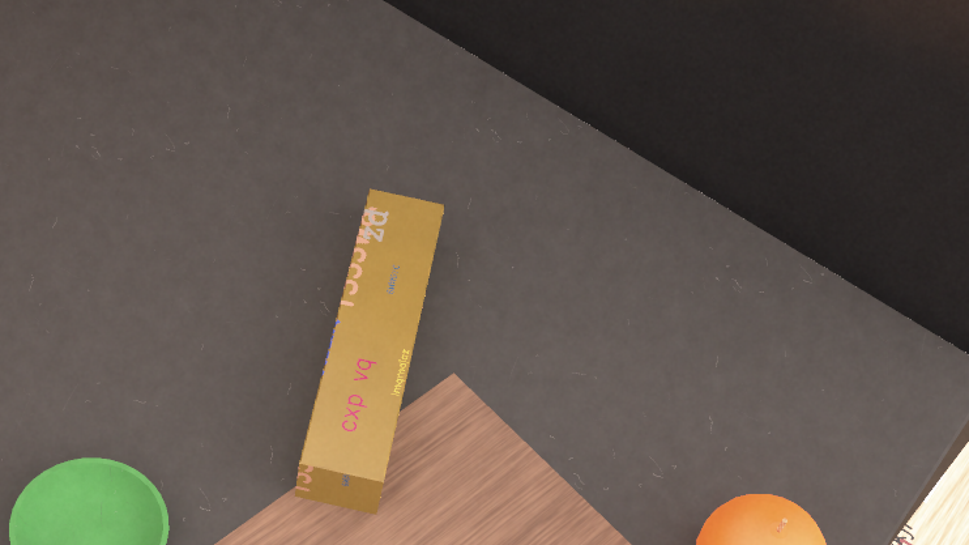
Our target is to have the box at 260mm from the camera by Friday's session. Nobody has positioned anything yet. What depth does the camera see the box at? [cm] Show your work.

Real size ≈ 4.4 cm
Endpoints: (331, 342), (410, 359)
Size in the image = sqrt((410 - 331)^2 + (359 - 342)^2) = 81 px
Focal length ≈ 1690 px
Distance from the camera = focal length * real size / size in the image = 1690 * 4.4 / 81 = 91.8 cm
